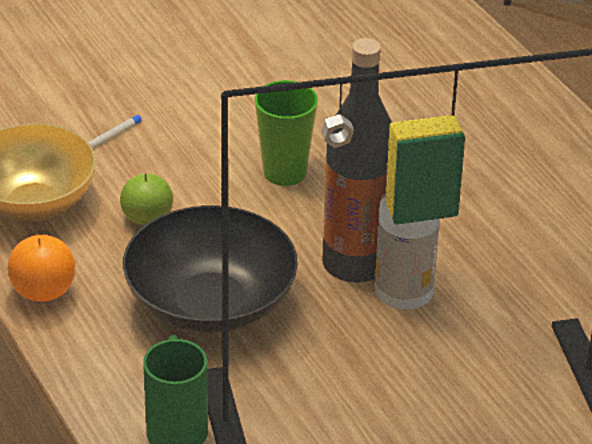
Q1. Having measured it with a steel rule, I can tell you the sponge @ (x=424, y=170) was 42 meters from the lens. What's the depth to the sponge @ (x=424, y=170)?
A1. That 42 meters doesn't fit this picture. I'd estimate 1.85 meters.

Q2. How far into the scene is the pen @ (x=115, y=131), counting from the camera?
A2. 2.43 meters

